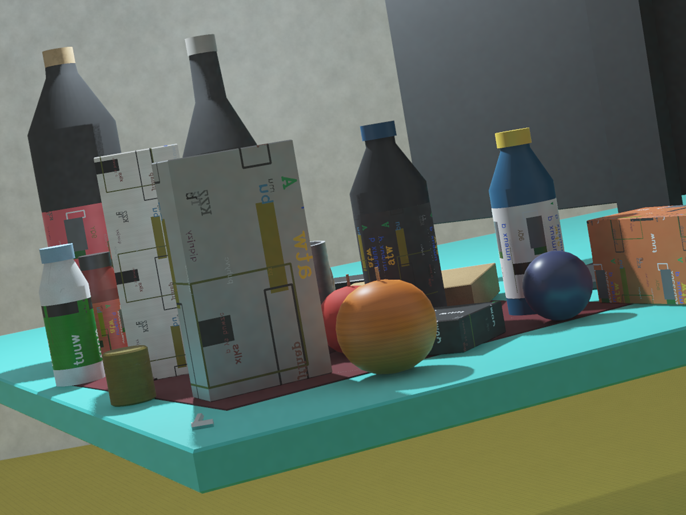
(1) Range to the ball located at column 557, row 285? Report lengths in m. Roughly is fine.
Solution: 1.2
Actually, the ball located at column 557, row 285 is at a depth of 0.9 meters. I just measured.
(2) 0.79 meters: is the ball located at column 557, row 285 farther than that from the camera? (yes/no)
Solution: Yes.
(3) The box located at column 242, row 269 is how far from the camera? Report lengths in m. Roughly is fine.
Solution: 0.84
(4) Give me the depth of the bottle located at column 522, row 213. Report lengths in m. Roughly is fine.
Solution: 0.96
